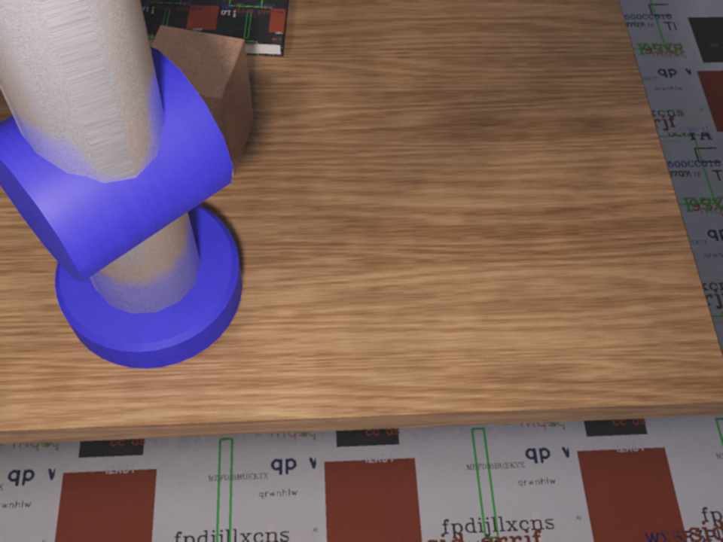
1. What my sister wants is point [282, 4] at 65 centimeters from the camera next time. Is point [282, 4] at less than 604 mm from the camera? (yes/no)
no
